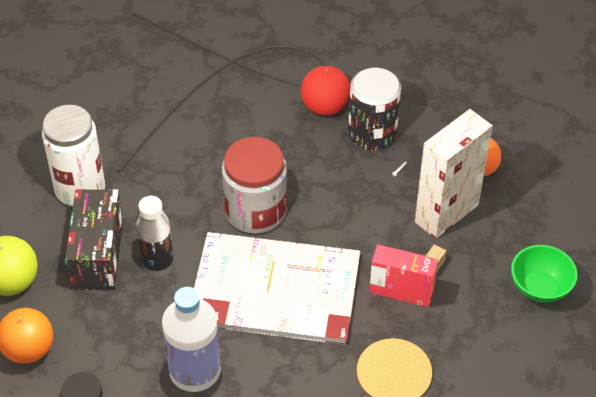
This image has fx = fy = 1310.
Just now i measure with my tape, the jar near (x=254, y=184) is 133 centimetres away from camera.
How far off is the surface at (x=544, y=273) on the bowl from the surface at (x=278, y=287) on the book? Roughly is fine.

It comes to 28 centimetres.

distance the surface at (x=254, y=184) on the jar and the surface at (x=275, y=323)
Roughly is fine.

It comes to 14 centimetres.

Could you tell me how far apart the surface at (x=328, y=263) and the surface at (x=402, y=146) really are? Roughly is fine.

I get 19 centimetres.

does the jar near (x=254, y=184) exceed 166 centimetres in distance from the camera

no

